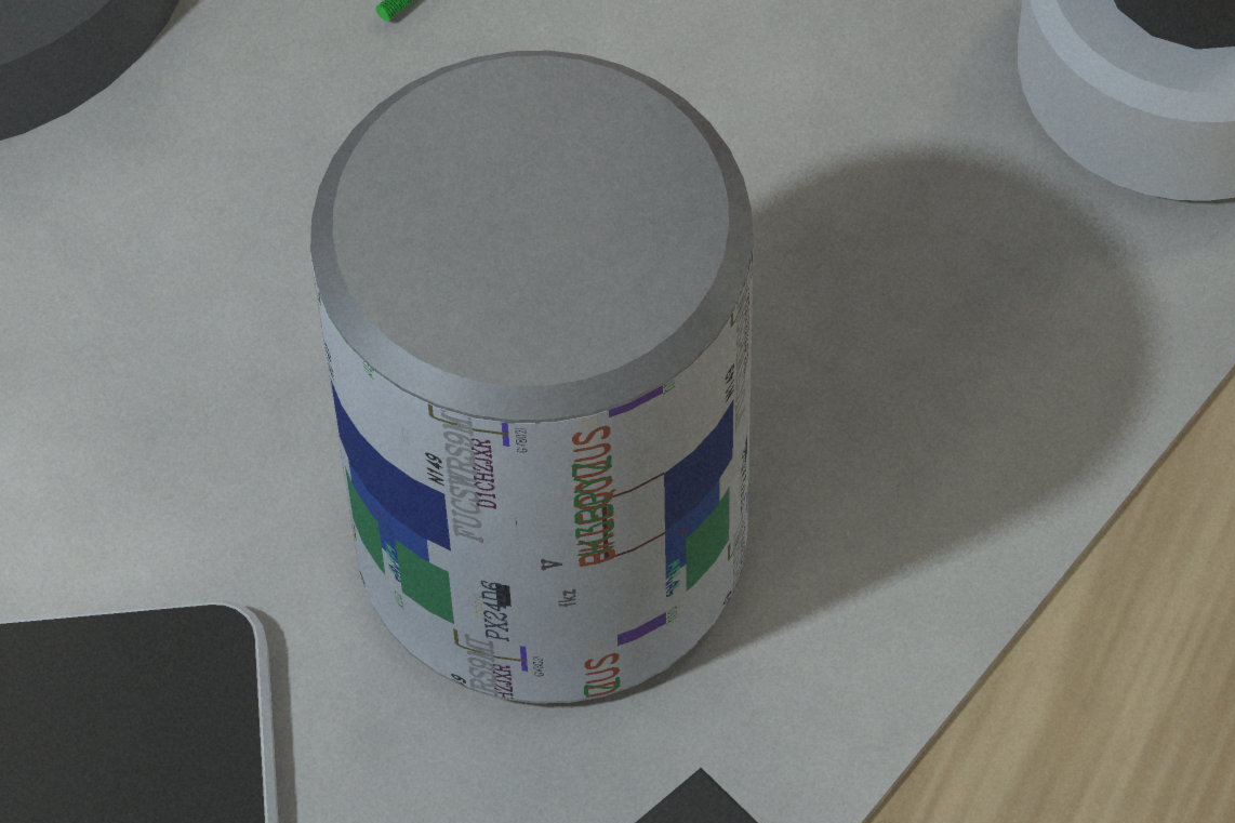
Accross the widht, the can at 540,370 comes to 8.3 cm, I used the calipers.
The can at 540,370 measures 8.3 cm across.
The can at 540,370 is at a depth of 75.7 cm.
